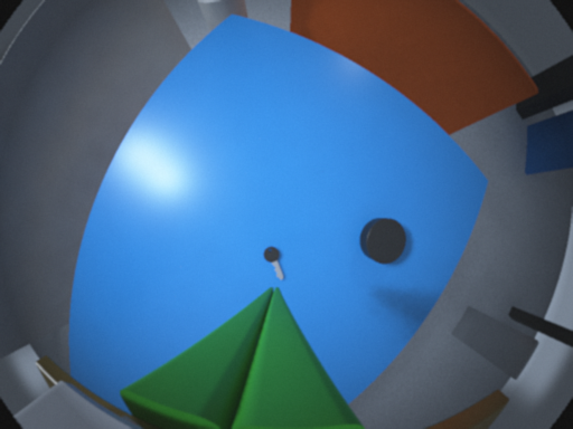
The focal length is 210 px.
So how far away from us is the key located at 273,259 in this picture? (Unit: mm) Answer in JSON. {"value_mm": 239}
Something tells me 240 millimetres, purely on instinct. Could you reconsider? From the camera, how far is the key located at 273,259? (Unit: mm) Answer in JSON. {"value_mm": 239}
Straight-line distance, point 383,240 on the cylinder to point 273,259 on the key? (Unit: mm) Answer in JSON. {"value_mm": 127}
